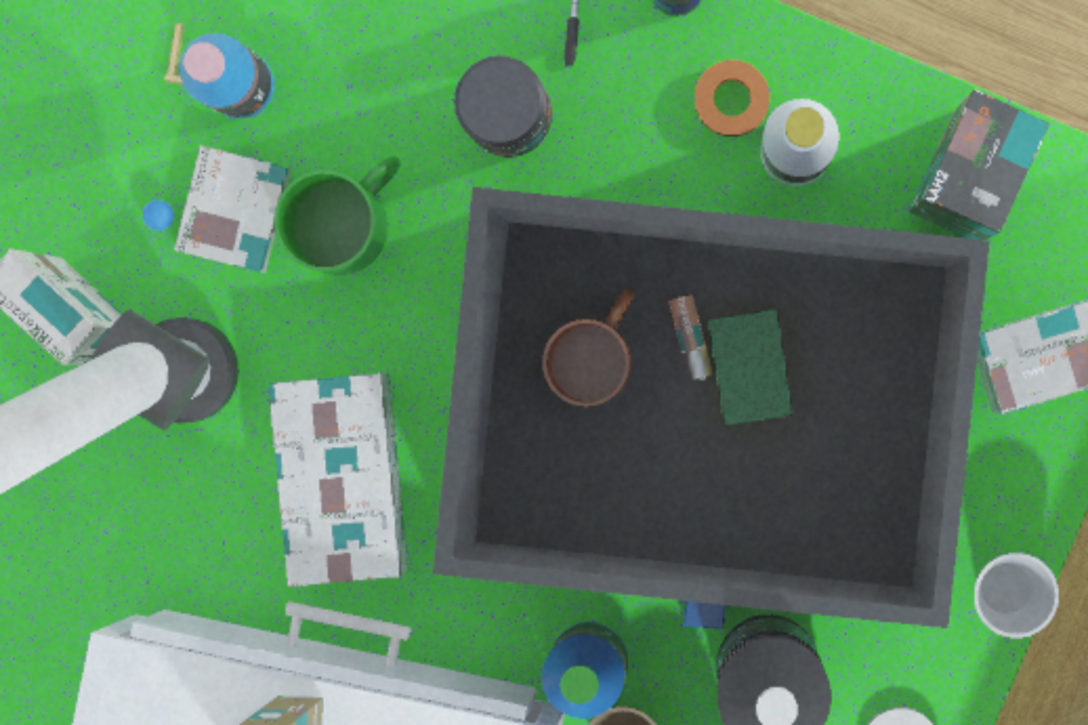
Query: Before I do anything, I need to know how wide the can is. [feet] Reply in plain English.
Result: The physical width of the can comes out to 0.3 feet.
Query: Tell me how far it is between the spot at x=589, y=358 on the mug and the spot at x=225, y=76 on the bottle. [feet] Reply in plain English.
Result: A straight line from the spot at x=589, y=358 on the mug to the spot at x=225, y=76 on the bottle would be 1.3 feet long.
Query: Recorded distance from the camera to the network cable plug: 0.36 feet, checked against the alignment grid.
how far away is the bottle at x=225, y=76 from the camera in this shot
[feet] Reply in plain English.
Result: Seen from the camera, the bottle at x=225, y=76 lies at a depth of 7.2 feet.
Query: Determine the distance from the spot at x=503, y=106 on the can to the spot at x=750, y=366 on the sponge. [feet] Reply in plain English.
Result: From the spot at x=503, y=106 on the can to the spot at x=750, y=366 on the sponge it is 1 foot.
